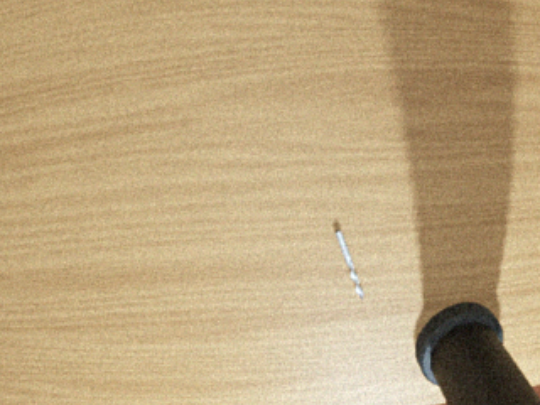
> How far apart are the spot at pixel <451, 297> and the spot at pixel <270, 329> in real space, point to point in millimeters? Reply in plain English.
A string stretched from the spot at pixel <451, 297> to the spot at pixel <270, 329> would measure 171 mm.
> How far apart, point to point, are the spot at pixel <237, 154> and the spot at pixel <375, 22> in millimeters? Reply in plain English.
The Euclidean distance from the spot at pixel <237, 154> to the spot at pixel <375, 22> measures 147 mm.
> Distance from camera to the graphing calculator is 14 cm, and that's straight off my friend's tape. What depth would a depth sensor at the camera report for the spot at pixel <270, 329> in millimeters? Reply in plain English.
The camera is separated from the spot at pixel <270, 329> by 416 mm.
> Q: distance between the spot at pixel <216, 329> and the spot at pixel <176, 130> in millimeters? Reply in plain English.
Measured point to point, the spot at pixel <216, 329> and the spot at pixel <176, 130> are 181 mm apart.
